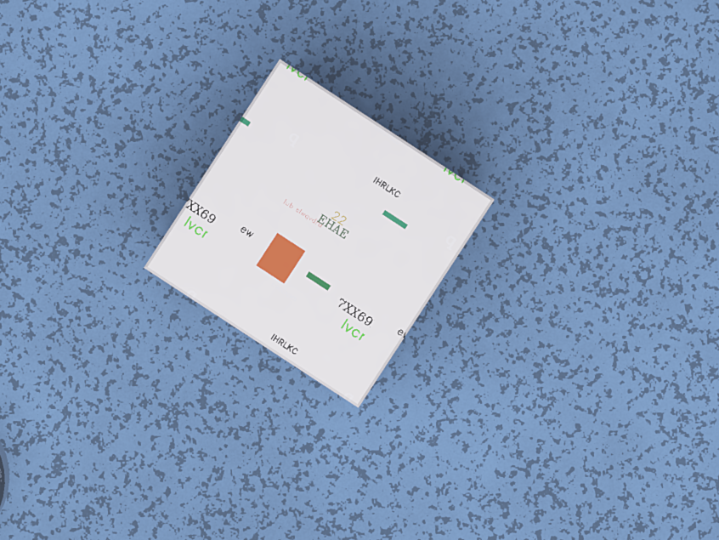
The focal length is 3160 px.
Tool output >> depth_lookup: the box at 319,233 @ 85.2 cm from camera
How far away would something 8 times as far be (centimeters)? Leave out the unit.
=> 681.6
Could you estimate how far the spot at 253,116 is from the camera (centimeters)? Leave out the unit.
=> 85.1
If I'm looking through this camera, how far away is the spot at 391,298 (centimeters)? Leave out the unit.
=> 85.2
